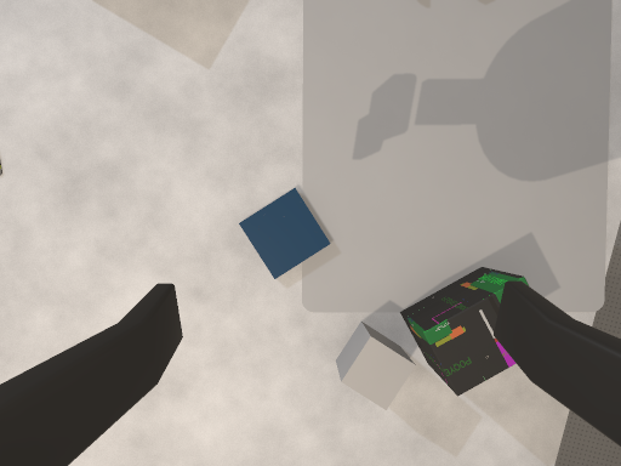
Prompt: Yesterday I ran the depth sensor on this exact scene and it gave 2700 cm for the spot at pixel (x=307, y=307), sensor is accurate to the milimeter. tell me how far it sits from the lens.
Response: I think there's been a mix-up: it looks like 26.2 cm, not 2700 cm.

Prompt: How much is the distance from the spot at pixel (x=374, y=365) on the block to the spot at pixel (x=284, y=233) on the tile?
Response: 11 cm.

